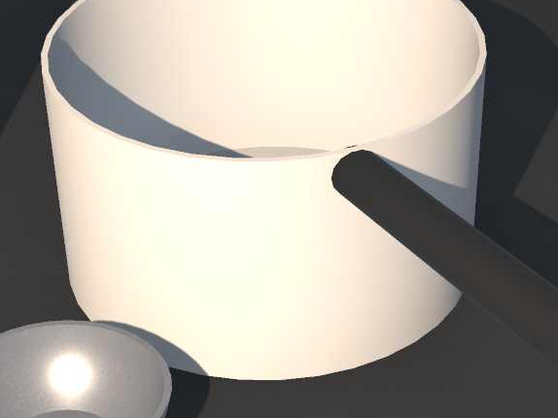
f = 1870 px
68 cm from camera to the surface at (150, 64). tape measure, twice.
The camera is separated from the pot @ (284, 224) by 57 cm.
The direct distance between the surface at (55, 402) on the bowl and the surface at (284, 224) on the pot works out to 9 cm.
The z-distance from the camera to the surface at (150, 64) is 68 cm.
